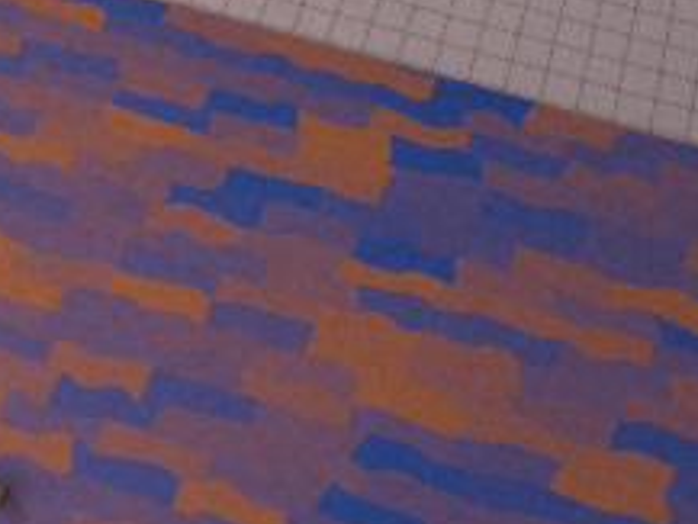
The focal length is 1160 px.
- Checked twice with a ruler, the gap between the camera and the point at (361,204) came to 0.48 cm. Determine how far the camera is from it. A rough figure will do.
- Roughly 0.48 meters. The 0.48 cm figure must have the wrong number or unit.
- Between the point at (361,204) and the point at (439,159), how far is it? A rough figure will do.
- ~0.04 meters
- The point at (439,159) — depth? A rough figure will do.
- ~0.5 meters
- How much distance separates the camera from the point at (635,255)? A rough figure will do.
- ~0.49 meters
